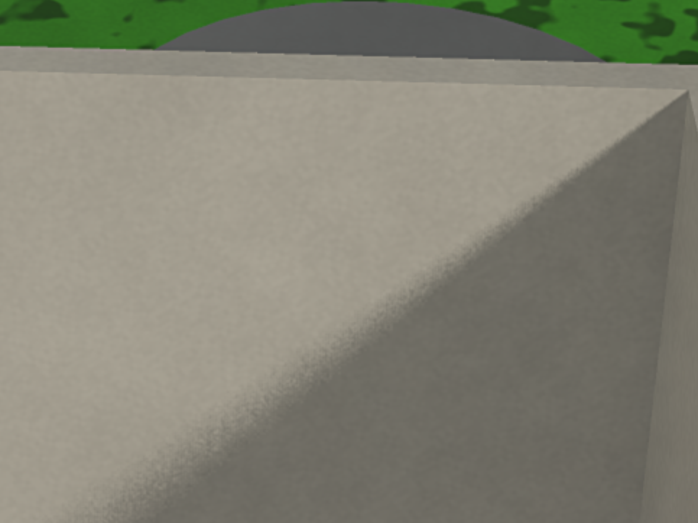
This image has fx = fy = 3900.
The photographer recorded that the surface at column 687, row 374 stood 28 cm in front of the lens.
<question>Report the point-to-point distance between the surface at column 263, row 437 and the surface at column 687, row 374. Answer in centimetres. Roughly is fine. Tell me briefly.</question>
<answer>Straight line: 4 cm.</answer>
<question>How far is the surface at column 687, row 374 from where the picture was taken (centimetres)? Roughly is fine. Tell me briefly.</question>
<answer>It's 28 cm, as stated.</answer>
